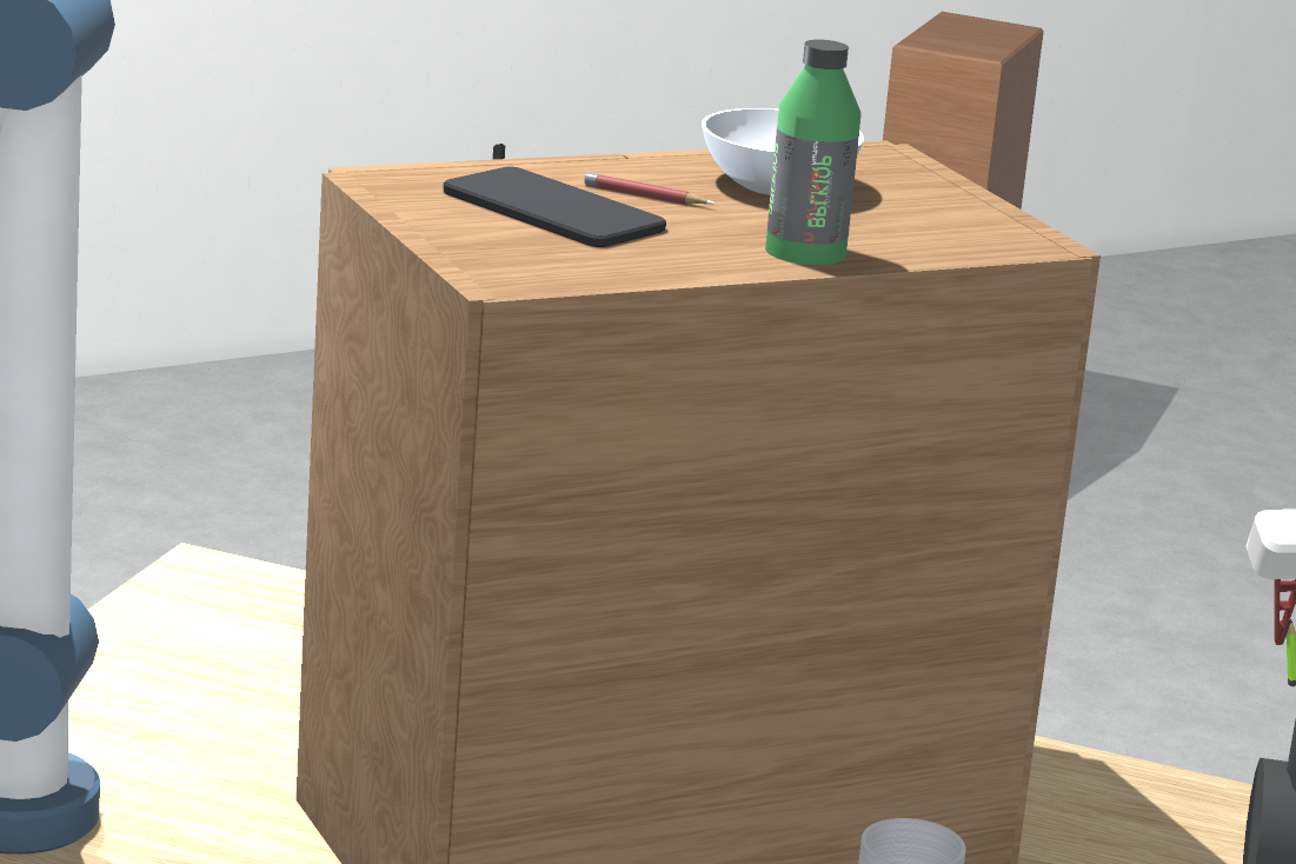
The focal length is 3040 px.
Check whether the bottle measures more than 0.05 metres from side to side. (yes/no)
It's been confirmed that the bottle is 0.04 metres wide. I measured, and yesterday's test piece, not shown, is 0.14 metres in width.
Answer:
no
